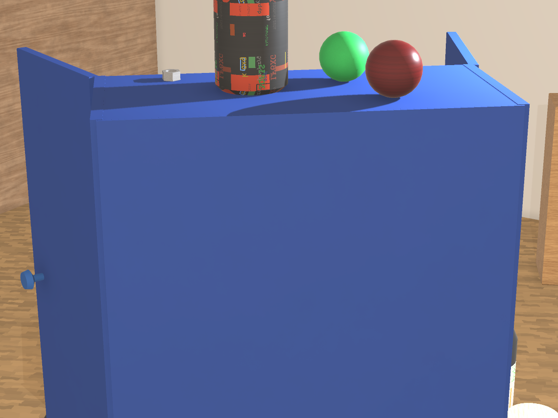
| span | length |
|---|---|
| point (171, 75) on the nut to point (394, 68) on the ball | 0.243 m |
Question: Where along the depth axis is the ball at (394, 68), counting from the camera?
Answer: ~1.062 m

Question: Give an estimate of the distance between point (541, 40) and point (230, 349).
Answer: ~3.495 m

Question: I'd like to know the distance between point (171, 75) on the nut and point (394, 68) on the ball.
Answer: 0.243 m

